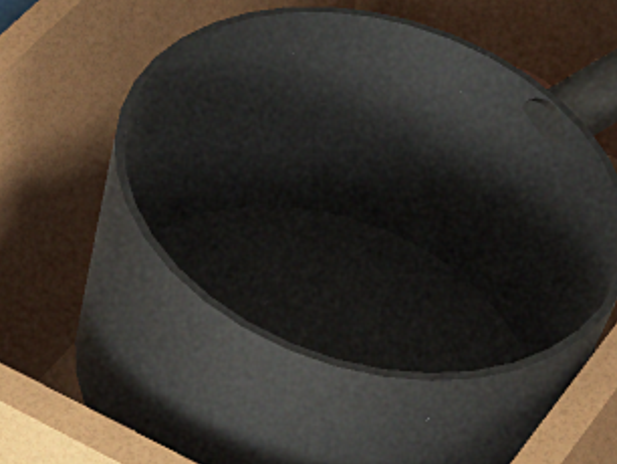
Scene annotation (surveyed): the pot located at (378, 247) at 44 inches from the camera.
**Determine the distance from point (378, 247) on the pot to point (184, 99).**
approx. 5 inches

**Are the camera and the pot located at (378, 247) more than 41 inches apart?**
yep

